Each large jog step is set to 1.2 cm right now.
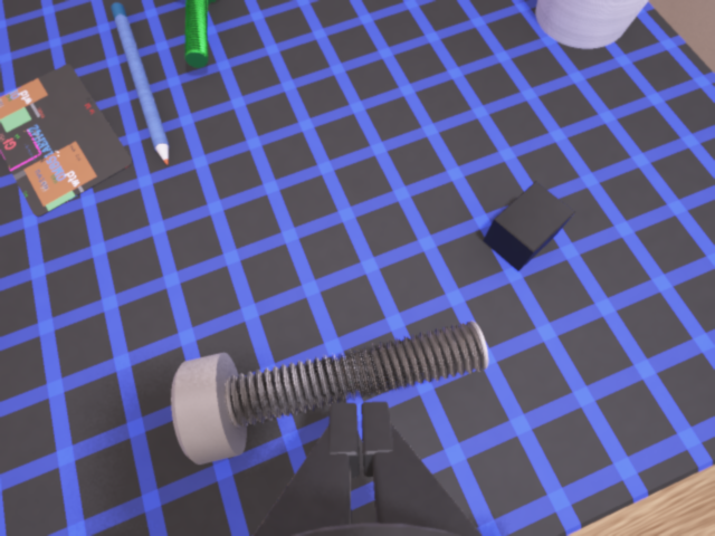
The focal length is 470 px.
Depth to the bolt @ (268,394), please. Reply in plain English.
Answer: The camera is 16.8 cm from the bolt @ (268,394).
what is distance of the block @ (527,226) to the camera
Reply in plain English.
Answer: I'd say 19.5 cm.
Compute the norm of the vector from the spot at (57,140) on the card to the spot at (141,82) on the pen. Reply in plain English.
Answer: I get 5.4 cm.
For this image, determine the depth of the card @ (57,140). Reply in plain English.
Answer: The camera is 24.8 cm from the card @ (57,140).
